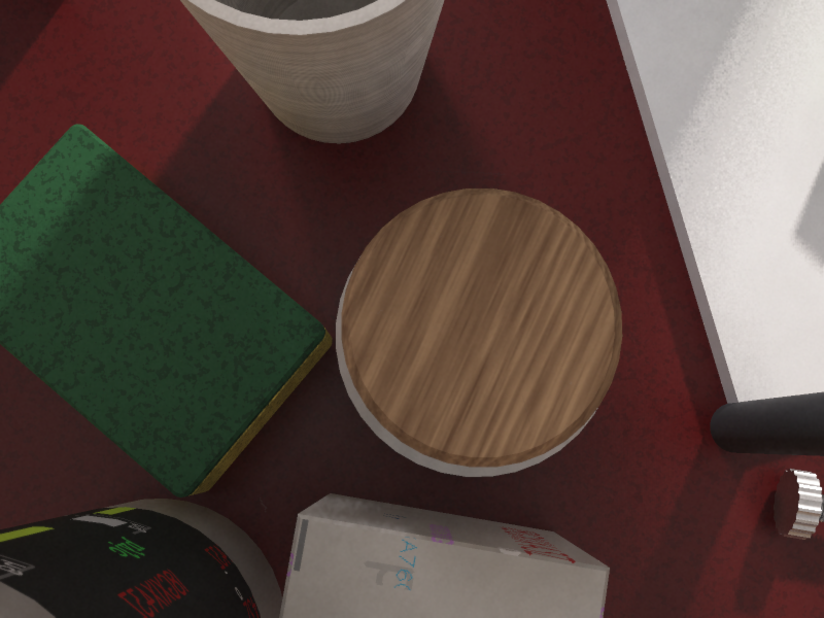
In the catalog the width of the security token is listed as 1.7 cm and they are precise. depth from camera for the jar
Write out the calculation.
Real size ≈ 5.8 cm
Edge pixels: (357, 263), (600, 402)
Apparent size = √((600 − 357)² + (402 − 263)²) = 280 px
Focal length ≈ 990 px
Distance from the camera = focal length × real size ÷ apparent size = 990 × 5.8 ÷ 280 = 20.5 cm
